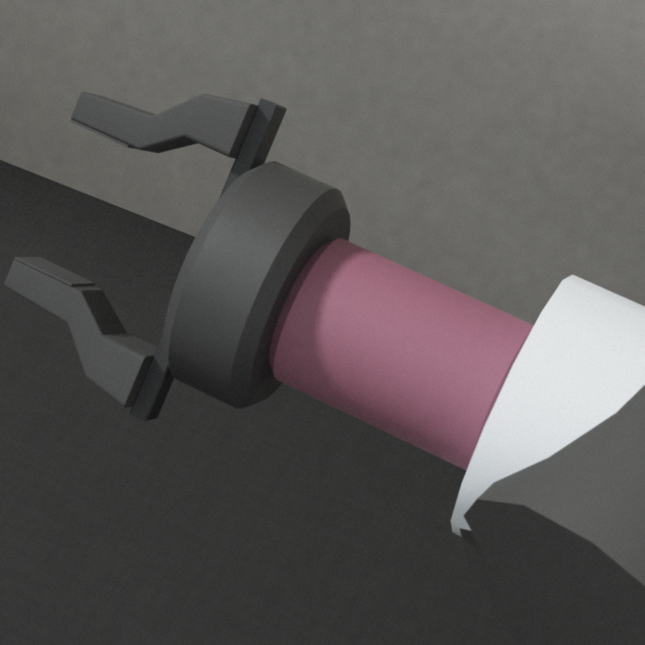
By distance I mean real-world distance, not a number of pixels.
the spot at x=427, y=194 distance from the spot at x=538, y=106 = 8.5 centimeters
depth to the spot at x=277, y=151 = 70.2 centimeters
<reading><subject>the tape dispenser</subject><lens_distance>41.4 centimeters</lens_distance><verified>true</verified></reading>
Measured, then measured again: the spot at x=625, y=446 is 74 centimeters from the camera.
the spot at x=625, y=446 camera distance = 74 centimeters
